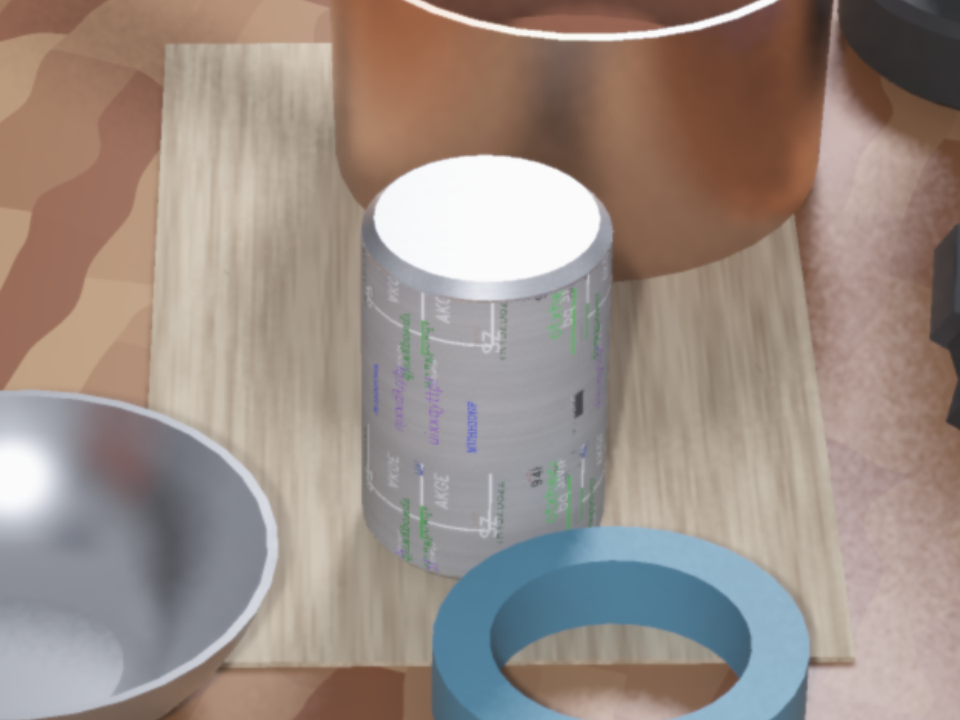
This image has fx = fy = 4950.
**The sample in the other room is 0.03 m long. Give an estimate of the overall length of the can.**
Approximately 0.12 m.

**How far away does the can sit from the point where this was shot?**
Approximately 1.44 m.

